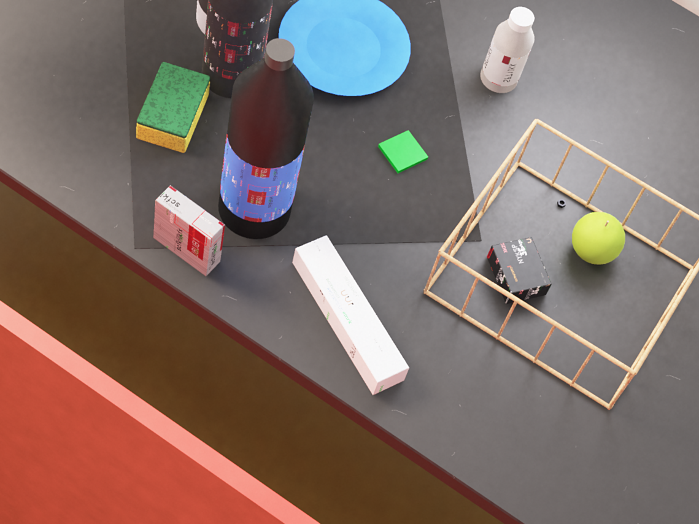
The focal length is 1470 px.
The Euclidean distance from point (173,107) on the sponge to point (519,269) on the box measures 0.5 metres.
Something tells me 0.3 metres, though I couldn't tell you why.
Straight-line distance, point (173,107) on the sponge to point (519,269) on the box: 0.5 metres.
